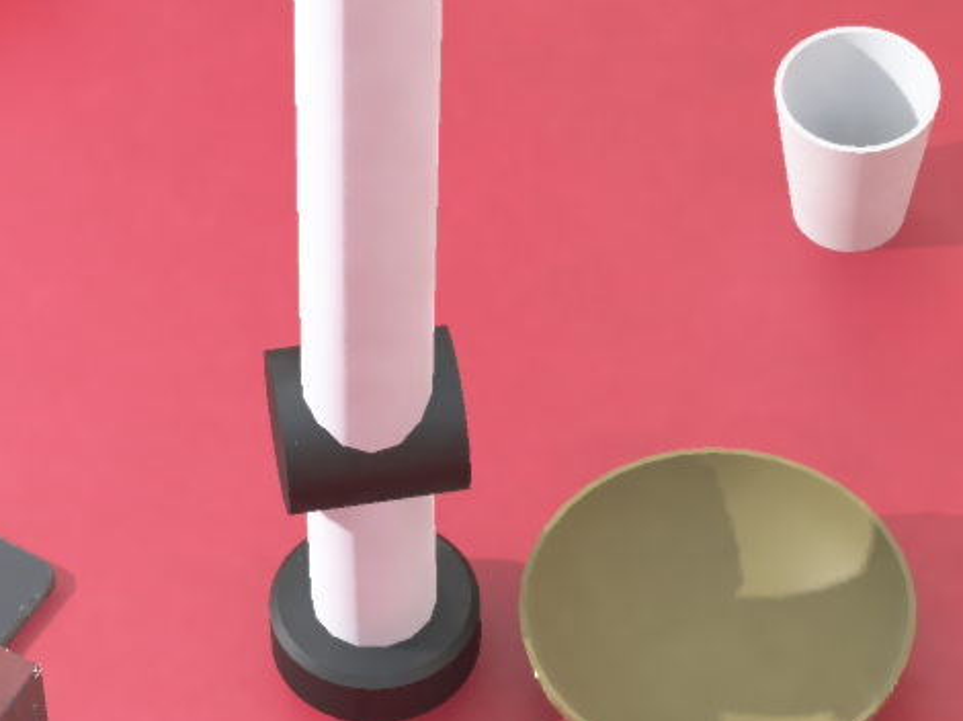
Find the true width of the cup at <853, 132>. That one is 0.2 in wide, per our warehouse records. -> I think there's been a mix-up: it looks like 0.2 feet, not 0.2 in.
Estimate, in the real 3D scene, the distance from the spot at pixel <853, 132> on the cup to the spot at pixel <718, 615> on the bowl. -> 0.9 feet
